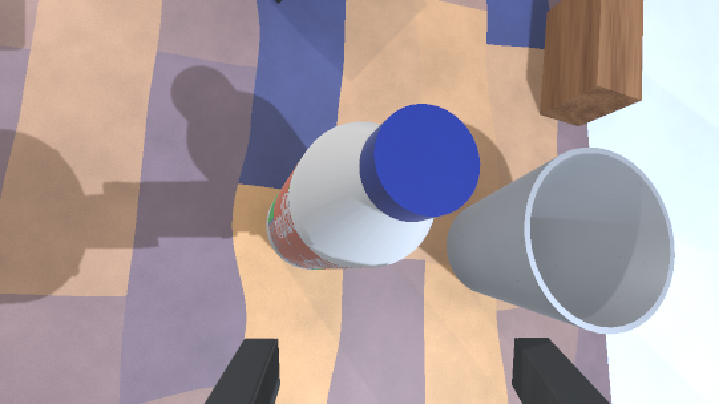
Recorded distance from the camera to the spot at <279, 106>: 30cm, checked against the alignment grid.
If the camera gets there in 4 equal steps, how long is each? That comes to 7.5cm.
